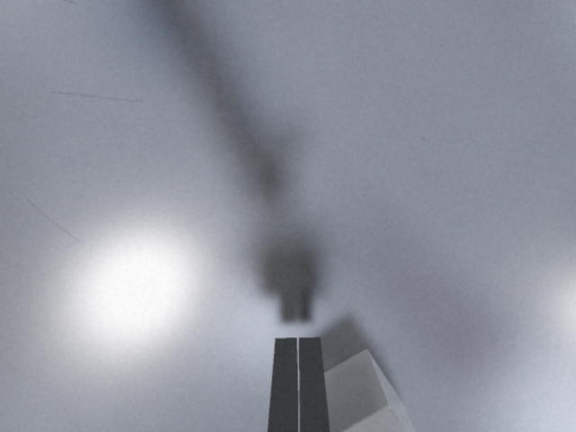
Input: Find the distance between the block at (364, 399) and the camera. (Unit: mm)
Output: 132
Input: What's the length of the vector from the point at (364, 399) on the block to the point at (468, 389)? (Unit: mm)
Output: 59
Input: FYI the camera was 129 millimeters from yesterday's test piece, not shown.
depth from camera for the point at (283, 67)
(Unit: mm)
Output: 134
